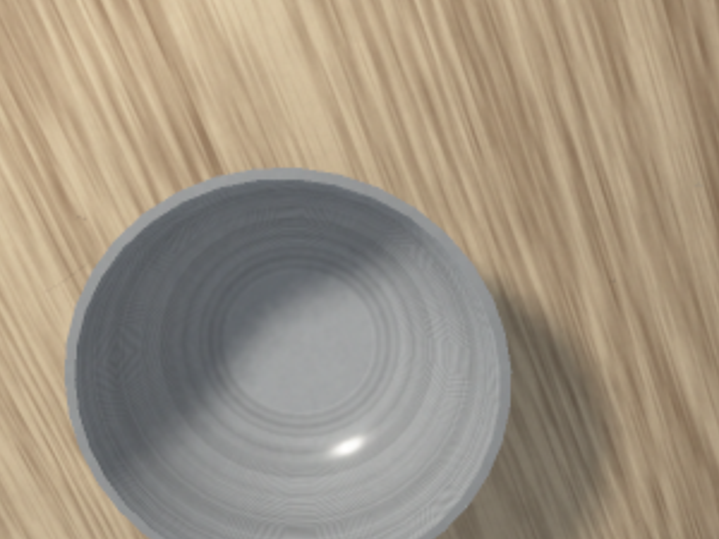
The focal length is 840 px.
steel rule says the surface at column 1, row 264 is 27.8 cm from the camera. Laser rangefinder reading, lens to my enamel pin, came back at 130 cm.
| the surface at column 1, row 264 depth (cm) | 27.8 |
